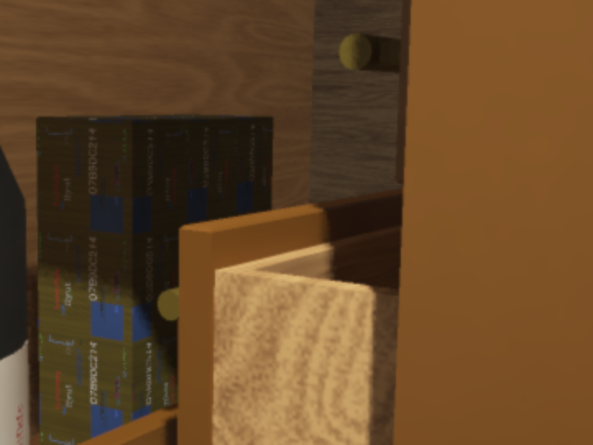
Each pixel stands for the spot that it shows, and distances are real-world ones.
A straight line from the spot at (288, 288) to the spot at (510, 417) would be 0.08 meters long.
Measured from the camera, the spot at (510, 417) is 0.22 meters away.
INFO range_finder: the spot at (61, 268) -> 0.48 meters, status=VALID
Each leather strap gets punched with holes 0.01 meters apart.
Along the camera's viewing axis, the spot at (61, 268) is 0.48 meters out.
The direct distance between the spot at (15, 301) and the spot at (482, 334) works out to 0.11 meters.
